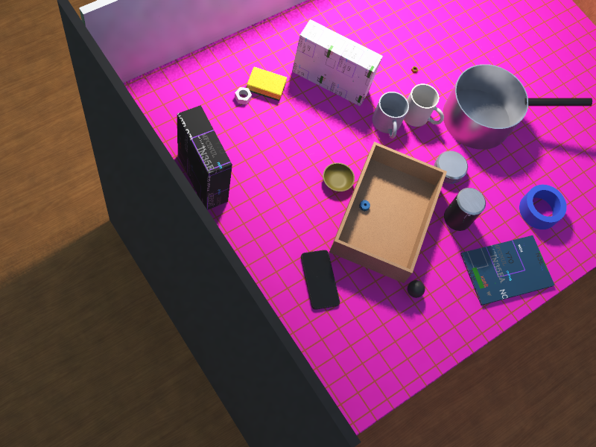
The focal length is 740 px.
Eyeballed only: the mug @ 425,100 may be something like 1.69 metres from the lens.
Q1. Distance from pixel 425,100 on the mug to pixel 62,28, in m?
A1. 1.64

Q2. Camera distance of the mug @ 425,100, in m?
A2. 2.02

